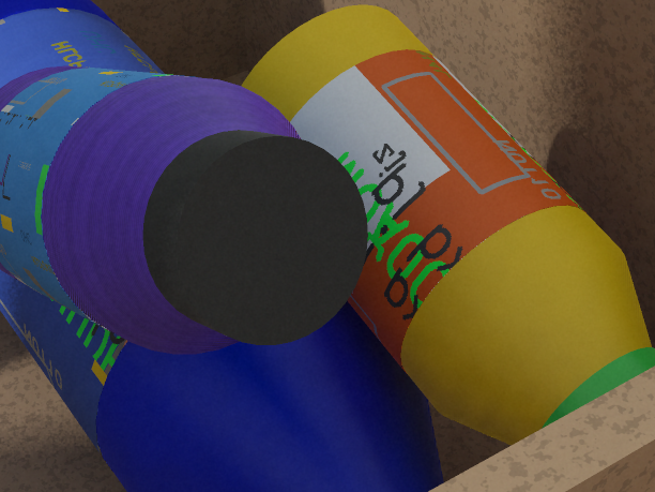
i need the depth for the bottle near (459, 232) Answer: roughly 25.4 cm
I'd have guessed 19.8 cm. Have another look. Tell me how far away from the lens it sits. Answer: roughly 25.4 cm
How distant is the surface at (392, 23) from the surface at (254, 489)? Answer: roughly 9.6 cm
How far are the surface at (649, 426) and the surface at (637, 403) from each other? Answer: roughly 0.4 cm
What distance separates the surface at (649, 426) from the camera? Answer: roughly 19.3 cm
